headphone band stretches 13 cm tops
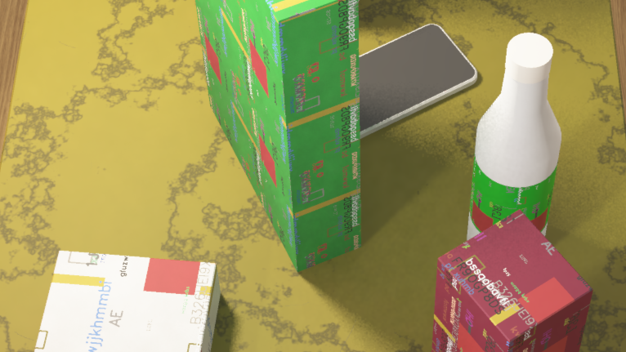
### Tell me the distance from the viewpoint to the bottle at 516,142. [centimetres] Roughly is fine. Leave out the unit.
106

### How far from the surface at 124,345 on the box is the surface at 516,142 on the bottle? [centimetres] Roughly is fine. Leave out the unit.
32

